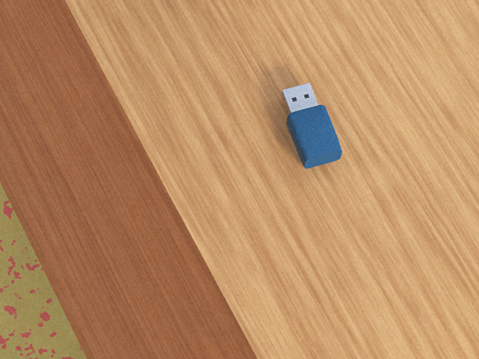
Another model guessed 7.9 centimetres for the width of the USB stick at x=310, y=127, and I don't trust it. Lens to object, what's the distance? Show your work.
Physical size ≈ 1.7 cm
Endpoints: (289, 132), (329, 117)
Size in the image = √((329 - 289)² + (132 - 117)²) = 43 px
Focal length ≈ 1830 px
Distance = focal length · physical size / size in the image = 1830 · 1.7 / 43 = 72.3 cm
